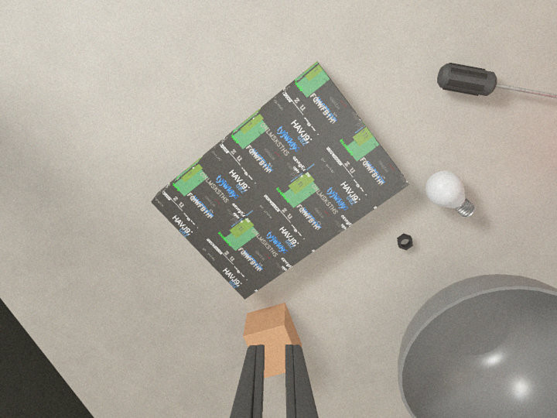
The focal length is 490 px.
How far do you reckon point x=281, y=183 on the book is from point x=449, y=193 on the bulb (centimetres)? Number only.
14

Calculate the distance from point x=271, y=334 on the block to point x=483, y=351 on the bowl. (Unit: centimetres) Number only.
21.9

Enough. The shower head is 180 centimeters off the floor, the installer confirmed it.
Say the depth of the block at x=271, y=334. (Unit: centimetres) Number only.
45.9

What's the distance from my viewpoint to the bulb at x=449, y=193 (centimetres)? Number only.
40.8

